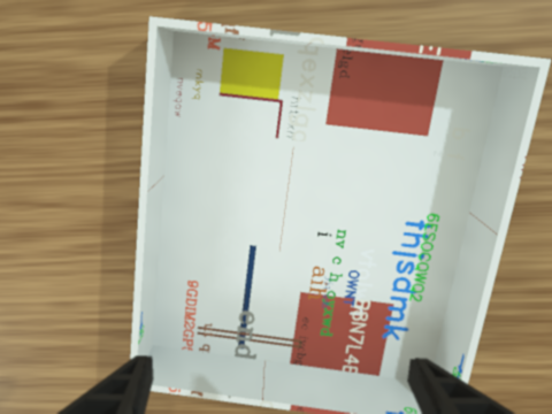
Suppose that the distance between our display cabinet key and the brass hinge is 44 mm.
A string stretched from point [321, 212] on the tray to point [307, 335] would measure 65 mm.
